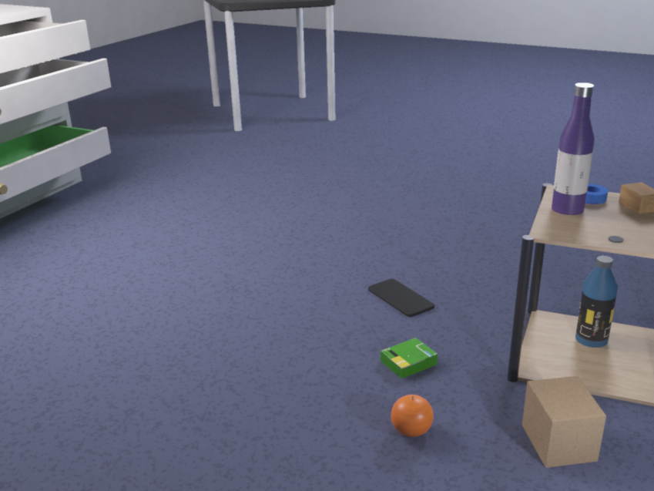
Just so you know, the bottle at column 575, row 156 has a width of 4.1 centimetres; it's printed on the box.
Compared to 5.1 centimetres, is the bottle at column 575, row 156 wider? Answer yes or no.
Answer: no
